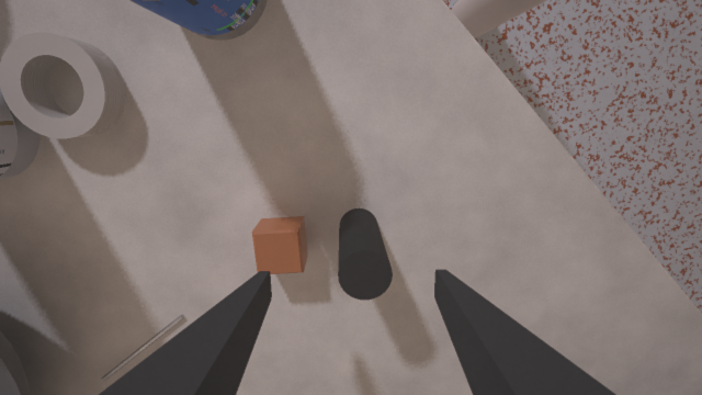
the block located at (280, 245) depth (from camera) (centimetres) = 20.2
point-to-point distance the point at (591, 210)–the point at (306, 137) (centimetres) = 18.9
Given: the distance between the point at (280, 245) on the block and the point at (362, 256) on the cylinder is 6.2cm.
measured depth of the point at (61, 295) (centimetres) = 23.6
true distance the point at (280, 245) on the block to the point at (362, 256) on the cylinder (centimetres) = 6.2
